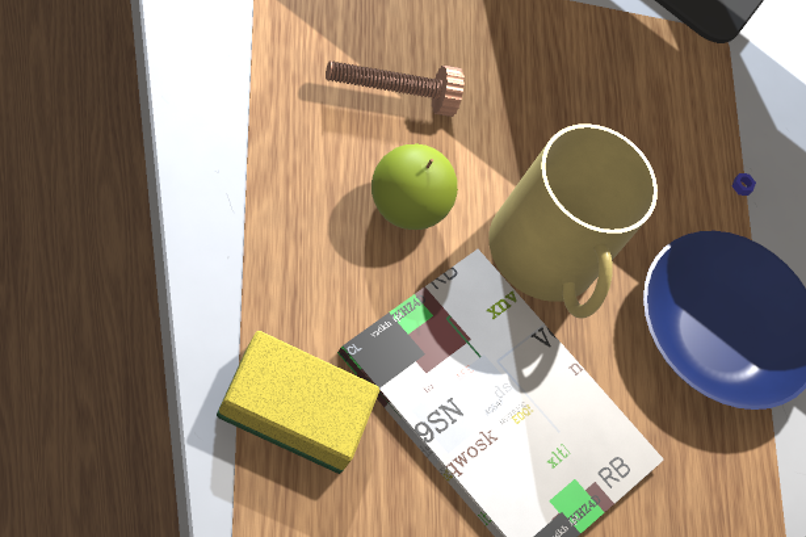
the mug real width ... 0.3 feet.
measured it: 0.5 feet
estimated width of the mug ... 0.5 feet.
